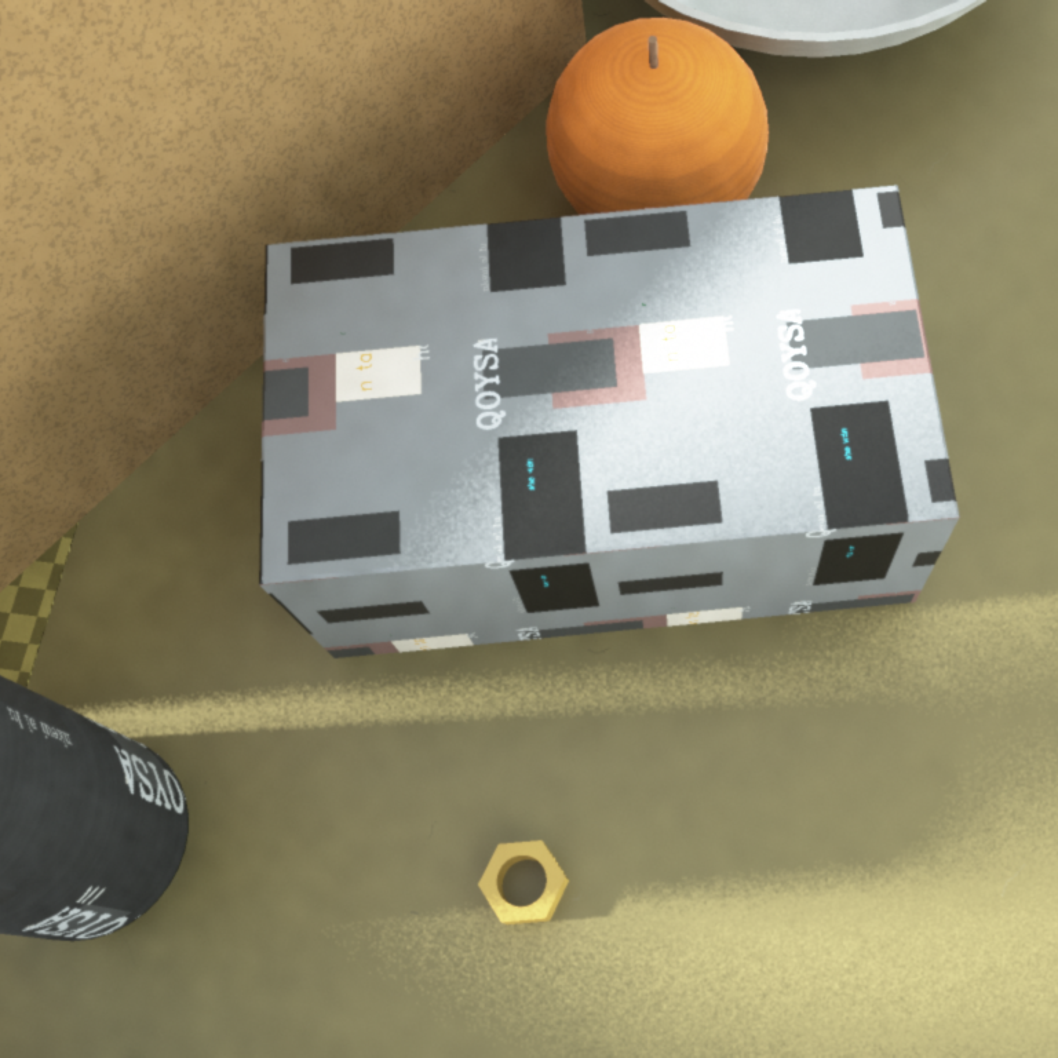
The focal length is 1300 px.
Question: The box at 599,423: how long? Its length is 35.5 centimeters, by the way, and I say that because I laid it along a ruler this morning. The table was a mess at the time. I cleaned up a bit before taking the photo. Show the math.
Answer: Real size = 35.5 cm (given)
So the length is 35.5 cm.
